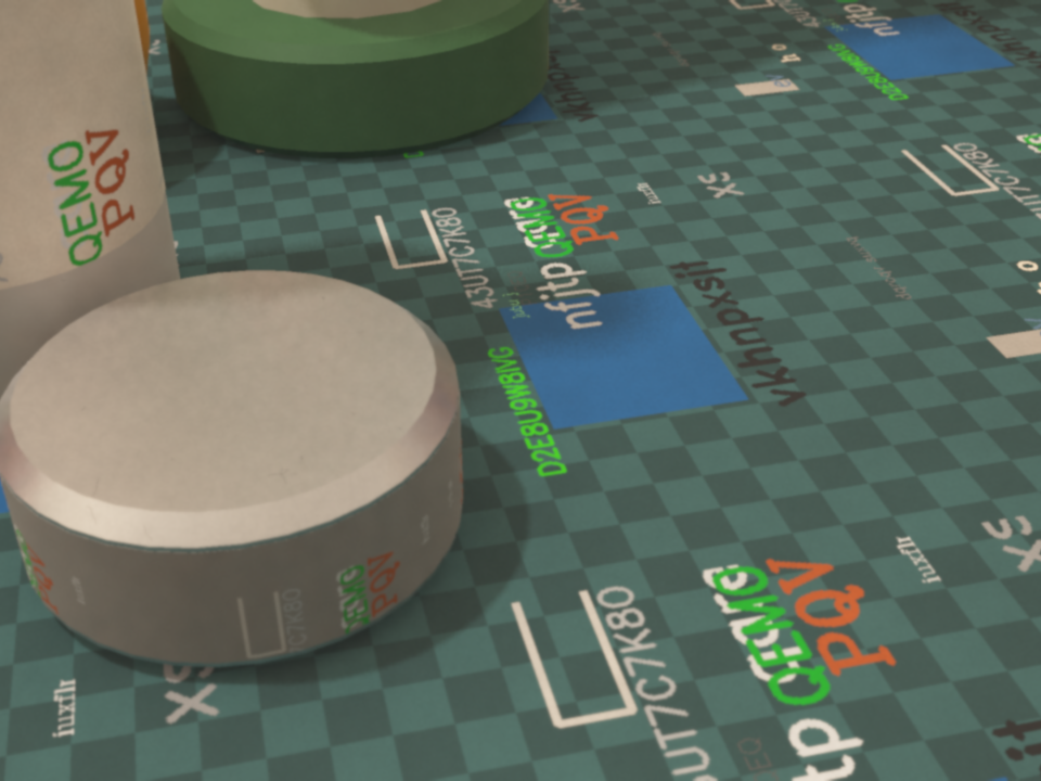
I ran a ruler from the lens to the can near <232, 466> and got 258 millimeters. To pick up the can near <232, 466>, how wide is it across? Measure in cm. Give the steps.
Depth = 25.8 cm (your figure)
Endpoints: (11, 516), (460, 418)
Size in pixels = sqrt((460 - 11)**2 + (516 - 418)**2) = 460 px
Focal length ~ 1350 px
Actual size = depth * size in pixels / focal length = 25.8 * 460 / 1350 = 8.8 cm
